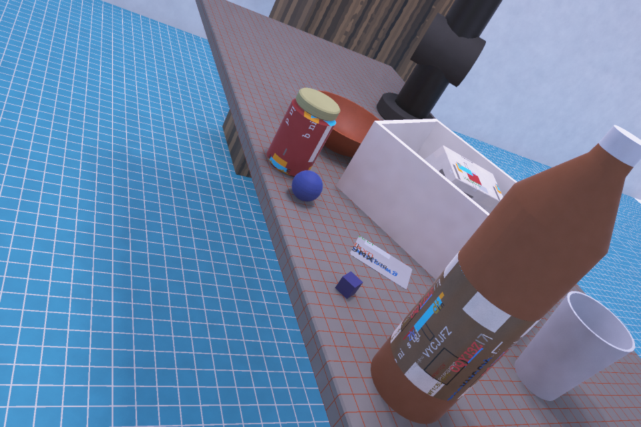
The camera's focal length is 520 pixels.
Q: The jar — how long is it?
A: 12.5 centimeters.
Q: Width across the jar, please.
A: 6.6 centimeters.
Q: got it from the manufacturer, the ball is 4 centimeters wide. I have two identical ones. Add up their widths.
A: 8 centimeters.
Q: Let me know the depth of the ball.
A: 69.1 centimeters.
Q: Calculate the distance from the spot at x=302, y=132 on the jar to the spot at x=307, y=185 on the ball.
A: 7.7 centimeters.
